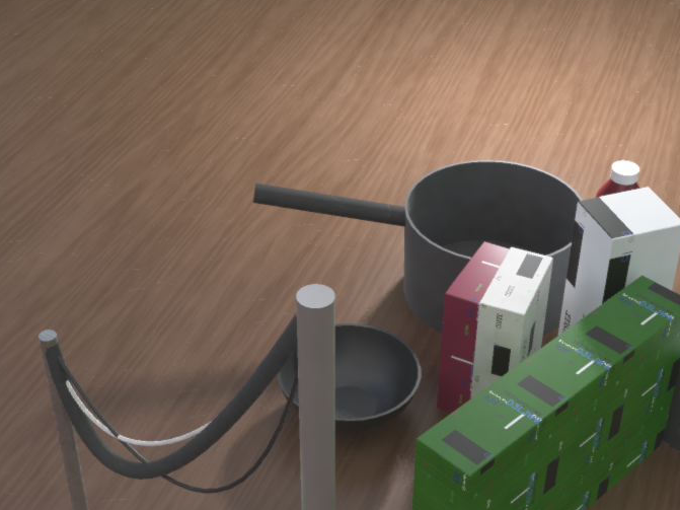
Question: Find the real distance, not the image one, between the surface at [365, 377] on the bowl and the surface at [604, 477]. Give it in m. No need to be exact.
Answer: Approximately 0.27 metres

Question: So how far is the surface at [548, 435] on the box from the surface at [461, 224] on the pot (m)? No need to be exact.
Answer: Approximately 0.5 metres

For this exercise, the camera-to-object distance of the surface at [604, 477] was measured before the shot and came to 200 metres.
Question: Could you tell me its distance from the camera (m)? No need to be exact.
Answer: I think there's been a mix-up: it looks like 1.12 metres, not 200 metres.

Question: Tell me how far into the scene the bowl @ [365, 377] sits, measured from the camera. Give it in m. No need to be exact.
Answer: Approximately 1.25 metres

